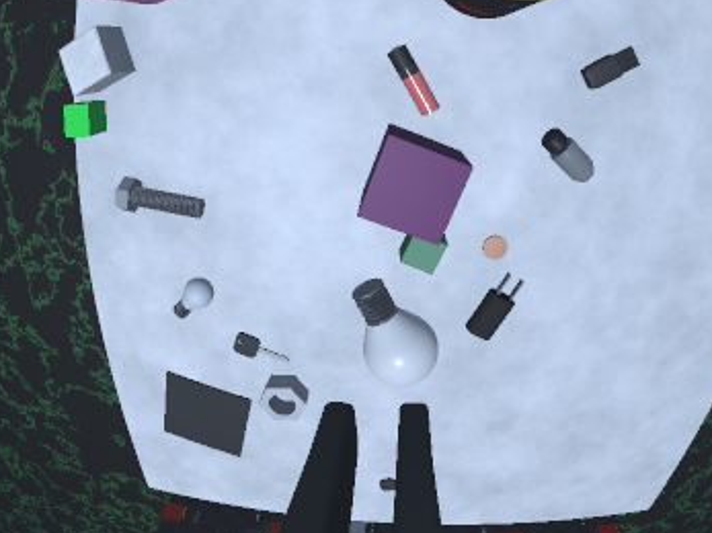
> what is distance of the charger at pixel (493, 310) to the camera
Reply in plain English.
Maybe 355 mm.
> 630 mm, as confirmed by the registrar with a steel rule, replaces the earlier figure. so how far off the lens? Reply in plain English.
You said it's 630 mm.
